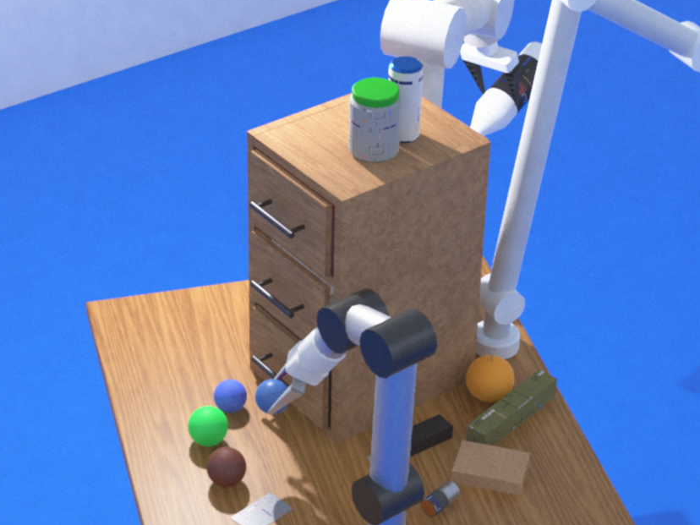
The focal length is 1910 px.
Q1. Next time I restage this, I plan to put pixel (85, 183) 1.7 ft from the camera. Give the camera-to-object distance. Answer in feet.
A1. 16.6 ft

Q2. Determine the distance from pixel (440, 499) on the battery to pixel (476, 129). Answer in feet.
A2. 3.3 ft

